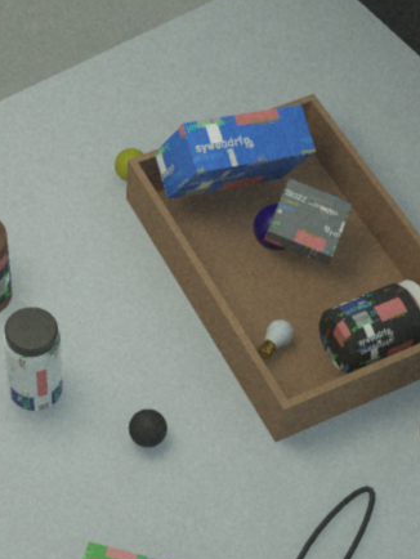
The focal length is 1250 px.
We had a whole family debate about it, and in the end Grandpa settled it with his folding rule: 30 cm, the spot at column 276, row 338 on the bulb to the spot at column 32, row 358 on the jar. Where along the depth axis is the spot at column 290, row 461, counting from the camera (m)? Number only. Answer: 1.4
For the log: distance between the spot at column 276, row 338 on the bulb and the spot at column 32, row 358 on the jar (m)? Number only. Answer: 0.3
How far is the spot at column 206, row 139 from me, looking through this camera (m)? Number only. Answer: 1.46
